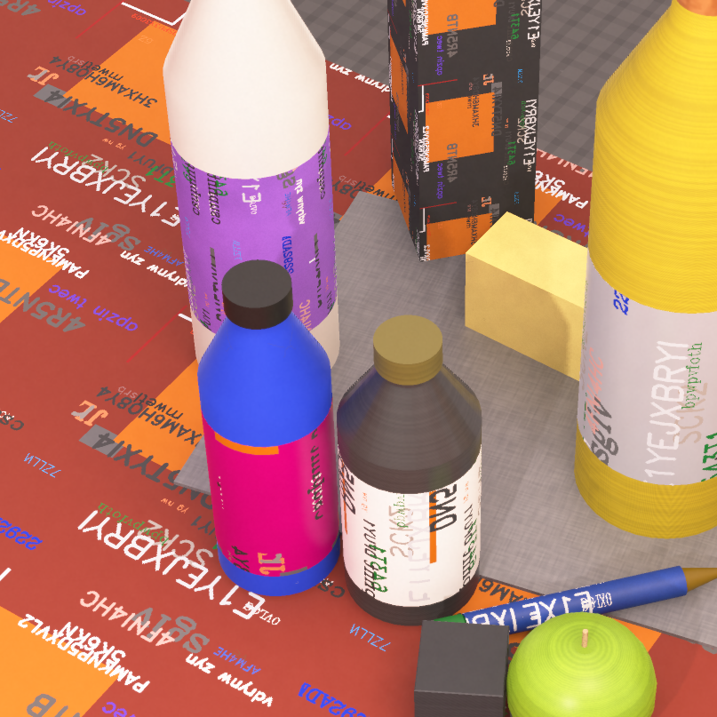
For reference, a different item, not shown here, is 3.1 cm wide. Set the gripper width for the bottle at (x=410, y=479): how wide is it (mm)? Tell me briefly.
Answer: Probably around 63mm.
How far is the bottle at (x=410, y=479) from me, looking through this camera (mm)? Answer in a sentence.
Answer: It's roughly 977mm from the lens.
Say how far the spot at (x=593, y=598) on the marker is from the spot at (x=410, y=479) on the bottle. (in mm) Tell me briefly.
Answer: About 125mm, straight-line.
